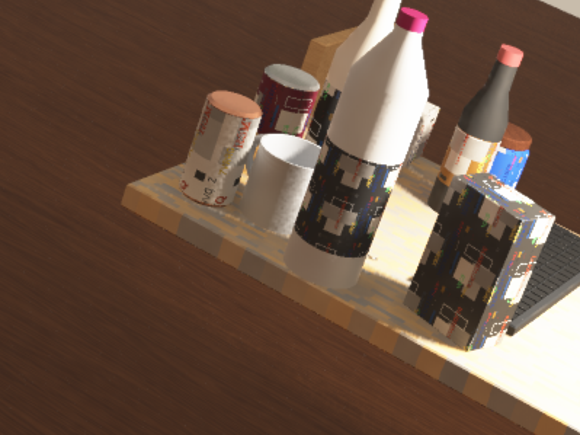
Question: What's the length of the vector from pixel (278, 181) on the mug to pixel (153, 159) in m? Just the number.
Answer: 1.9

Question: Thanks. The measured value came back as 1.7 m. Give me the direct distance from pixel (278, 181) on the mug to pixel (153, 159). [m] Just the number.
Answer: 1.7

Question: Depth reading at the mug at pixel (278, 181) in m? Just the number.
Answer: 1.6

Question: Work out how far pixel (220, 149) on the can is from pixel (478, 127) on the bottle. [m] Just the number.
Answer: 0.3

